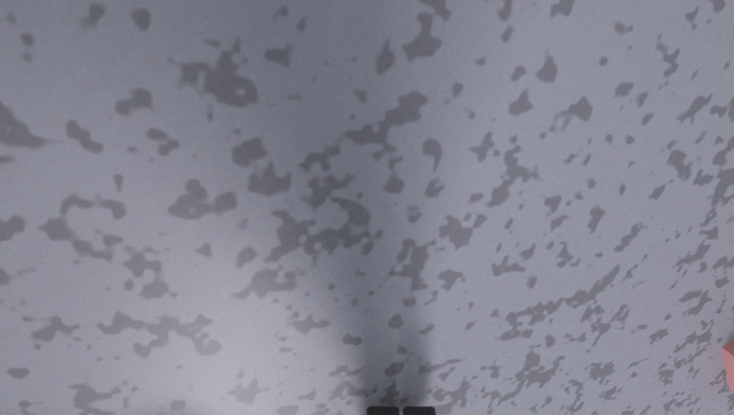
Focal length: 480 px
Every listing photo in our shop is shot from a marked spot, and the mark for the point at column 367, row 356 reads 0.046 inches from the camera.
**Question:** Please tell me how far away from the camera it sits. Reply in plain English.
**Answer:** About 4.6 inches, going by the photo. Is 0.046 inches a typo?

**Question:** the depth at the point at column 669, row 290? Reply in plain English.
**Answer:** The camera is 5.7 inches from the point at column 669, row 290.

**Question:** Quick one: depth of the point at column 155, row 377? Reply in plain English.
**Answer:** About 4 inches.

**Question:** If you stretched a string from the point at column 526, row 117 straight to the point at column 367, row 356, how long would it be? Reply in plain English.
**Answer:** The distance is about 2.6 inches.

